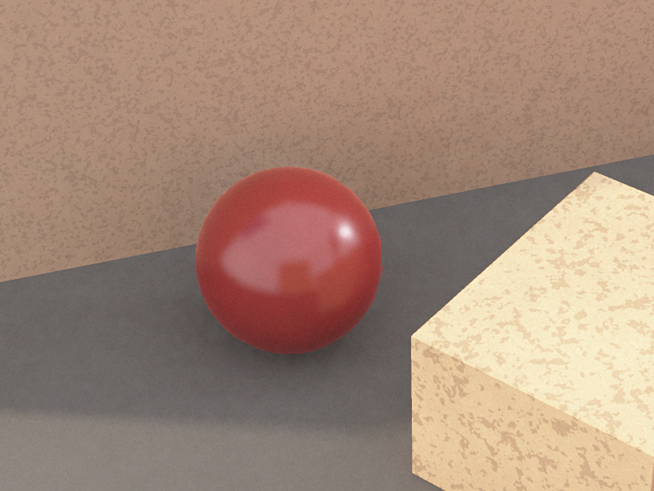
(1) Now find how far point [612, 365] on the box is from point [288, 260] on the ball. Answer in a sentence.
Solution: My estimate is 7.8 centimetres.
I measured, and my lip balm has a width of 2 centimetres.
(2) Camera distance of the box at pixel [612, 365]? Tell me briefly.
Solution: 35.9 centimetres, roughly.
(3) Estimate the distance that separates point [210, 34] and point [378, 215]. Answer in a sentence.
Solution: I get 7.2 centimetres.
